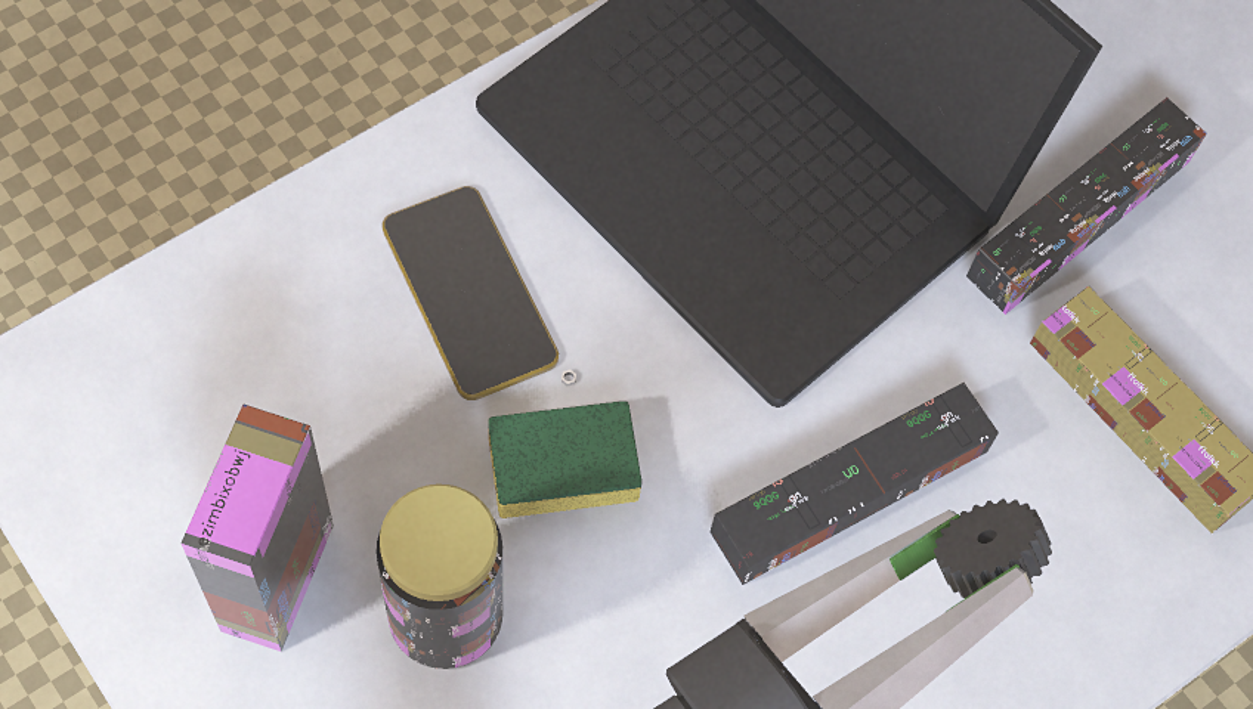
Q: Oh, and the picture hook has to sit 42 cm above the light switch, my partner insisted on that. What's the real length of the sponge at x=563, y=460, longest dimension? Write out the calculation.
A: Depth ≈ 131.0 cm
Endpoints: (492, 468), (636, 450)
Size in the image = √((636 − 492)² + (468 − 450)²) = 145 px
Focal length ≈ 1980 px
Physical size = depth × size in the image ÷ focal length = 131.0 × 145 ÷ 1980 = 9.6 cm
